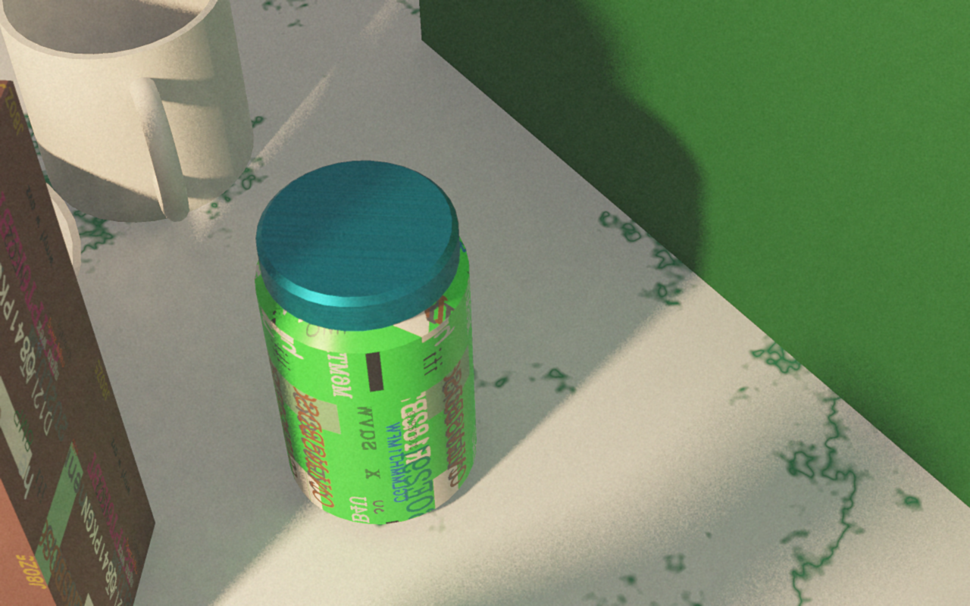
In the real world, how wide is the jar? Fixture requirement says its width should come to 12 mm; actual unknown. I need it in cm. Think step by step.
Distance from the camera ≈ 49.2 cm
Endpoints: (267, 346), (471, 338)
Size in pixels = √((471 − 267)² + (346 − 338)²) = 204 px
Focal length ≈ 1570 px
Physical size = distance from the camera × size in pixels ÷ focal length = 49.2 × 204 ÷ 1570 = 6.4 cm
